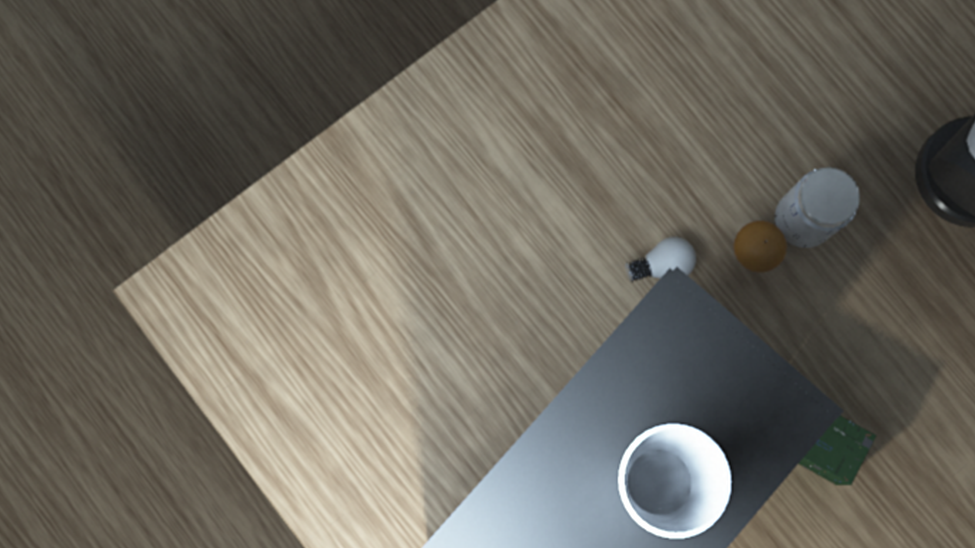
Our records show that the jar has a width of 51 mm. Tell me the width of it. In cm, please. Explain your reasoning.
Actual size = 5.1 cm (your figure)
No estimate is needed, so the answer is 5.1 cm.
